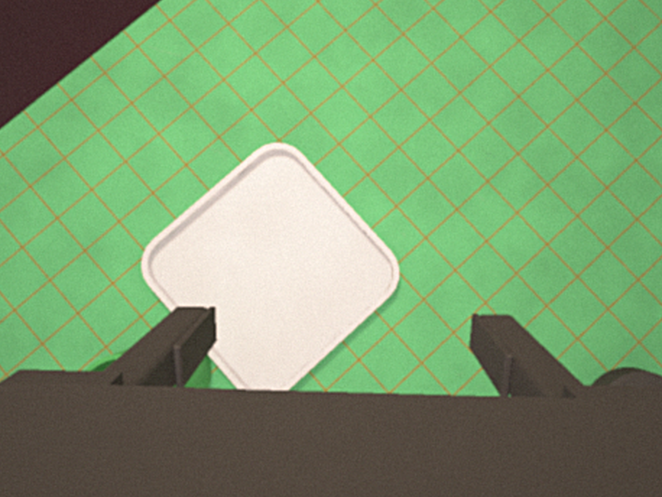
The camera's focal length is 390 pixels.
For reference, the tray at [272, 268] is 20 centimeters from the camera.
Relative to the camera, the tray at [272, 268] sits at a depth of 20 centimeters.
